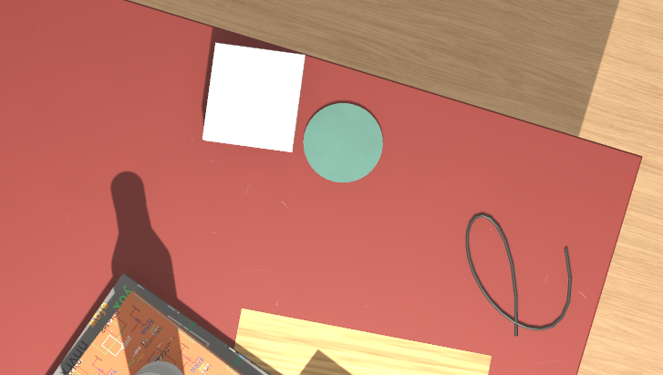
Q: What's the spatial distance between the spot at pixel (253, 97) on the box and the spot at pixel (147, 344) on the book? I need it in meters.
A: 0.3
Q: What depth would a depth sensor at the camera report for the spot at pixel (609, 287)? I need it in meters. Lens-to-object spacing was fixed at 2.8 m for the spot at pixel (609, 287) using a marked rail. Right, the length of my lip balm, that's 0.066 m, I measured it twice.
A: 2.8
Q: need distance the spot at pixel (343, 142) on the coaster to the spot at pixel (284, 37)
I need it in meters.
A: 0.96
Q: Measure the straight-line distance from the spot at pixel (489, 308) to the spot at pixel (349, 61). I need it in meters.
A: 1.01
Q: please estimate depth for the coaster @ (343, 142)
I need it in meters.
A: 1.87
